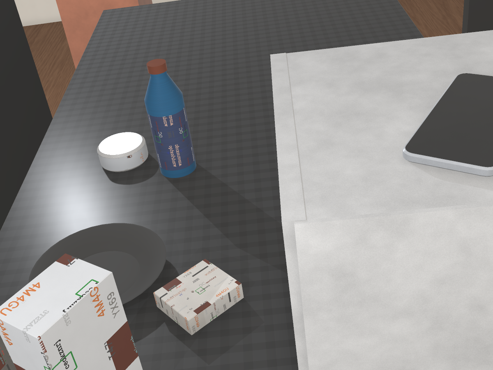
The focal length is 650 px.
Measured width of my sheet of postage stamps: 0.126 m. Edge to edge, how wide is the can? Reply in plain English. Width-wise, the can comes in at 0.083 m.
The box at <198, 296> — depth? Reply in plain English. Relative to the camera, the box at <198, 296> sits at a depth of 0.797 m.
